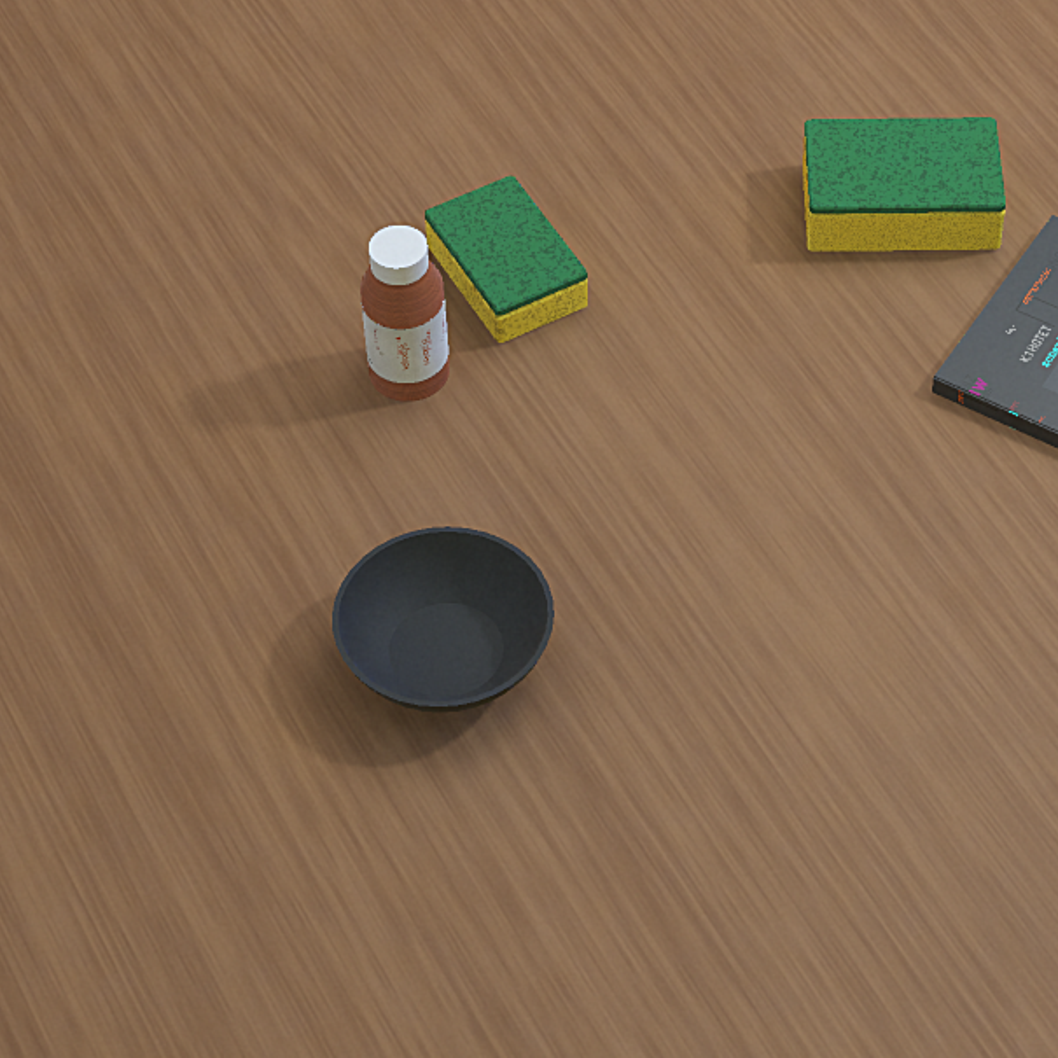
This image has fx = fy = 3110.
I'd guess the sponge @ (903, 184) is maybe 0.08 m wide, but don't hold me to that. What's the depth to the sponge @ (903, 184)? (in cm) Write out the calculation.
Physical size ≈ 7.5 cm
Edge pixels: (903, 120), (904, 249)
Apparent size = √((904 - 903)² + (249 - 120)²) = 129 px
Distance = focal length × physical size / apparent size = 3110 × 7.5 / 129 = 180.8 cm
